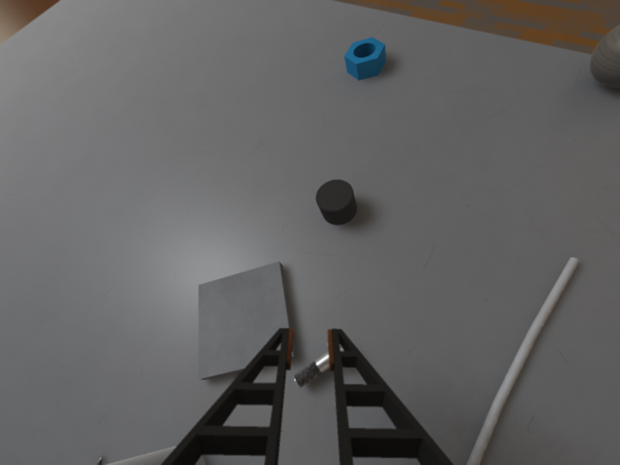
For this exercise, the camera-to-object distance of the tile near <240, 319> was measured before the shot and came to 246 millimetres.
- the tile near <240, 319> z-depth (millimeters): 246
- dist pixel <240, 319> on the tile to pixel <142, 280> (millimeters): 130
